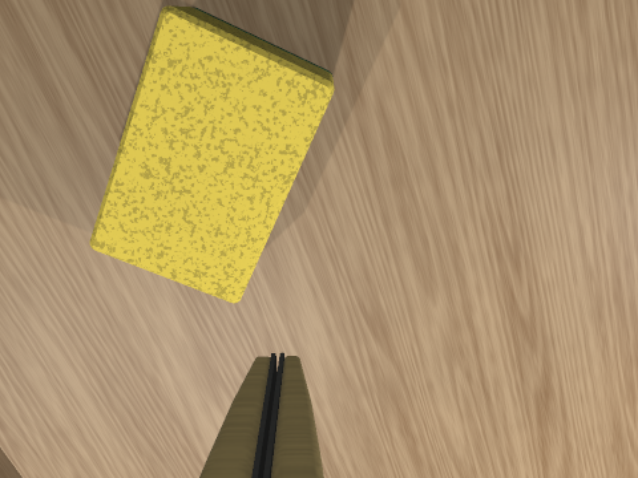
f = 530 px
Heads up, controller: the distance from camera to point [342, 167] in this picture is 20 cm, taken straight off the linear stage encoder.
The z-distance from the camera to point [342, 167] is 20 cm.
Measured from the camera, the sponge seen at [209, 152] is 16.4 cm away.
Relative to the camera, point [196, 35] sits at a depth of 15.1 cm.
